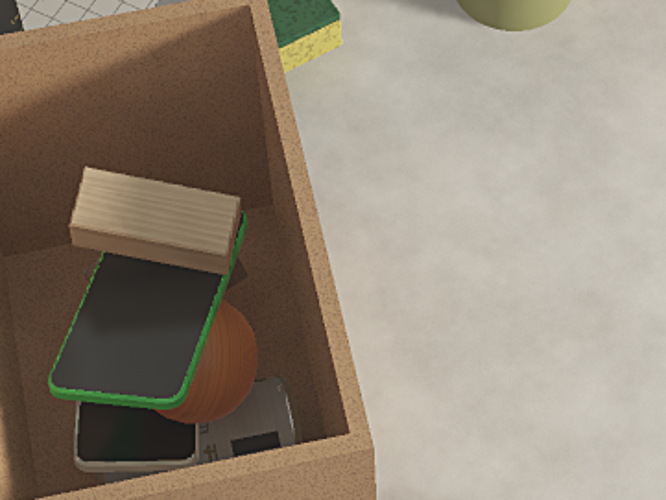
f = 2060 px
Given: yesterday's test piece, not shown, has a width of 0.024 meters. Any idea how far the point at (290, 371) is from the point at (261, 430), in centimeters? 9.7 centimeters
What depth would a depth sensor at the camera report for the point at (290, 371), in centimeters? 130.8 centimeters
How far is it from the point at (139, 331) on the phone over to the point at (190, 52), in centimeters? 17.3 centimeters
